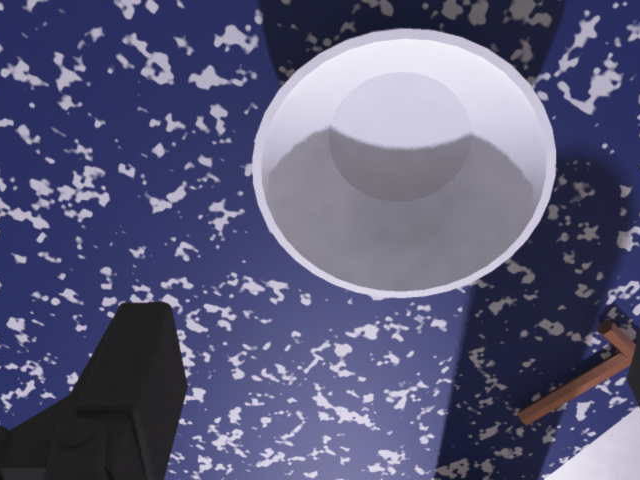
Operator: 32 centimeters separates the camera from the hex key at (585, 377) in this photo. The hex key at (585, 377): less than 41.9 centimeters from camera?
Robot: yes
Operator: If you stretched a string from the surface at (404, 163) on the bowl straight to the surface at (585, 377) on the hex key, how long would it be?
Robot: 14 centimeters
